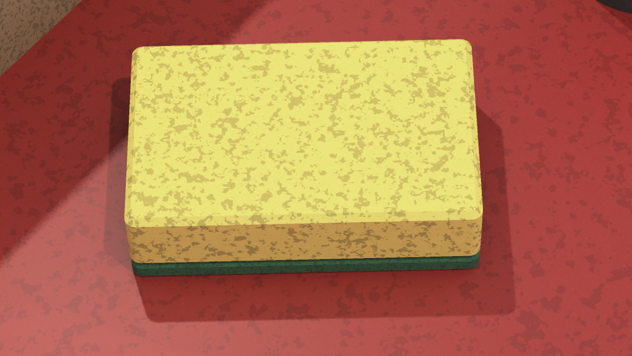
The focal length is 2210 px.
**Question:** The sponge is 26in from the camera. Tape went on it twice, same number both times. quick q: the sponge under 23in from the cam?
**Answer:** nope

